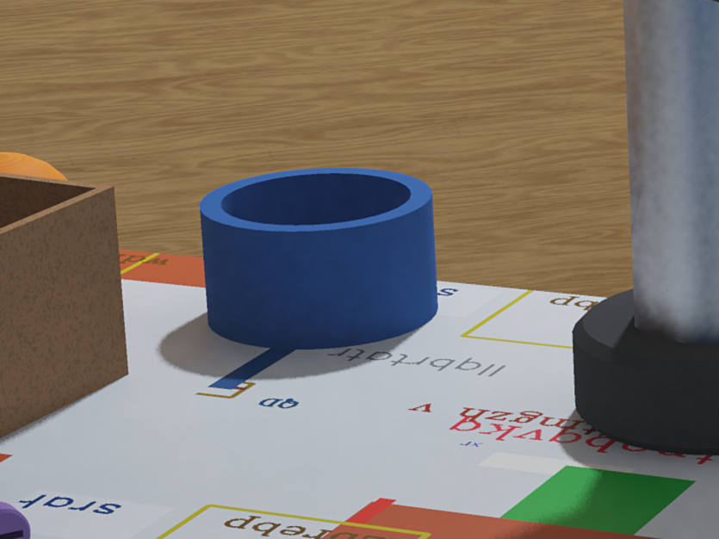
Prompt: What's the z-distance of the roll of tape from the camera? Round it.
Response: 1.4 metres

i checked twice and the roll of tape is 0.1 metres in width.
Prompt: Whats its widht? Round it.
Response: 0.1 metres

